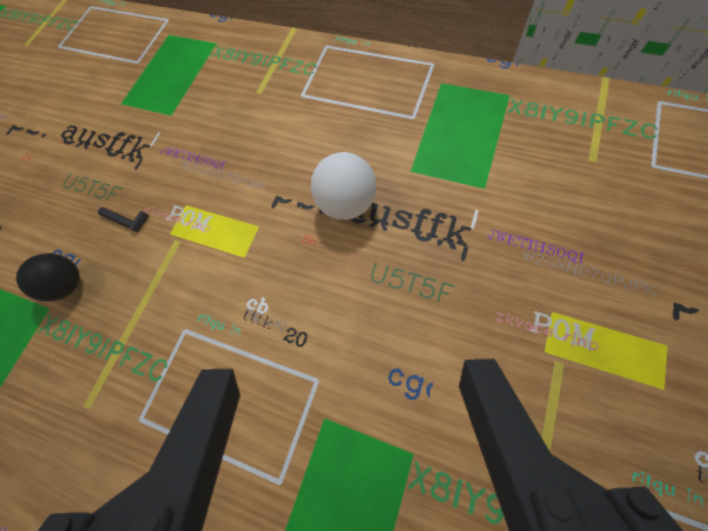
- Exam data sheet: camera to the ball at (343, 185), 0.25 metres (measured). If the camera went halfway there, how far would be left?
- 0.125 metres
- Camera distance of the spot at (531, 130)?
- Roughly 0.305 metres
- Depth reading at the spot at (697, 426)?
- Roughly 0.219 metres
